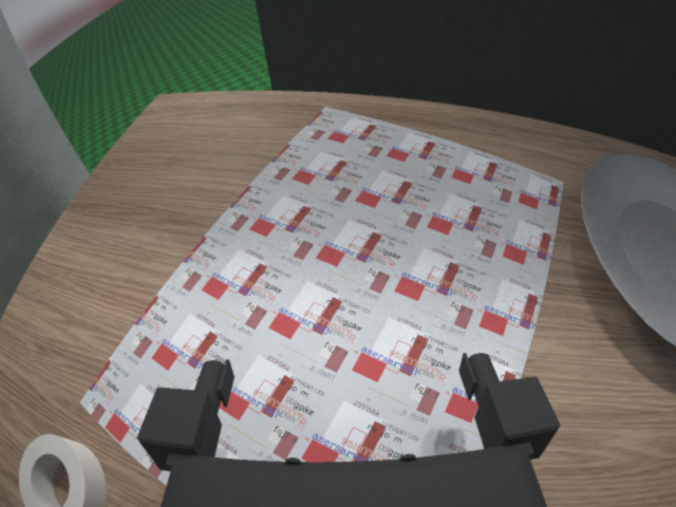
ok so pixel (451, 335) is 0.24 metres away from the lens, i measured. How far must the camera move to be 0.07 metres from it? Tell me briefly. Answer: It works out to 0.17 metres.
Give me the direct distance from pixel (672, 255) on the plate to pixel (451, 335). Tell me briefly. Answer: The distance from pixel (672, 255) on the plate to pixel (451, 335) is 0.24 metres.
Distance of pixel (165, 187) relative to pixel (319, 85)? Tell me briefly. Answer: The segment joining pixel (319, 85) and pixel (165, 187) has a length of 0.616 metres.
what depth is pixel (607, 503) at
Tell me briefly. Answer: Seen from the camera, pixel (607, 503) lies at a depth of 0.158 metres.
